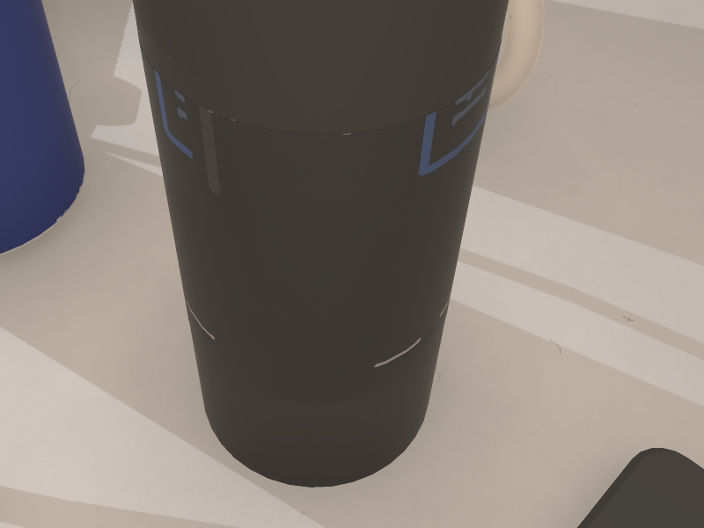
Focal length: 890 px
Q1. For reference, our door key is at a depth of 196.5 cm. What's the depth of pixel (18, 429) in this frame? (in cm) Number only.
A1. 22.5

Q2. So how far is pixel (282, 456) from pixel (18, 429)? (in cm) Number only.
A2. 7

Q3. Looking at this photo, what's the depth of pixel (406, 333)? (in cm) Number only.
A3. 17.8

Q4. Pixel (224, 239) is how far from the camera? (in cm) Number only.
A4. 15.4

